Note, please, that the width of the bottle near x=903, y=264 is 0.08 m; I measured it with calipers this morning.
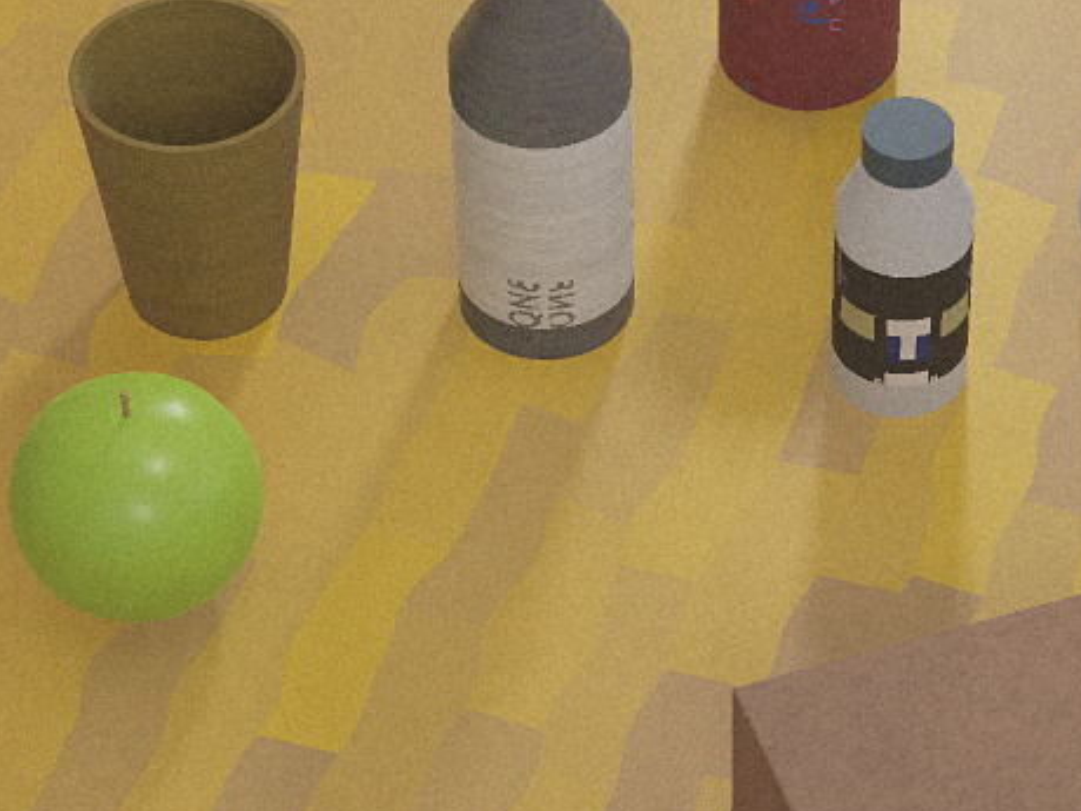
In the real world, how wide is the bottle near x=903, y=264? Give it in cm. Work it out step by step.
Physical size = 8.0 cm (from the question)
Answer: 8.0 cm
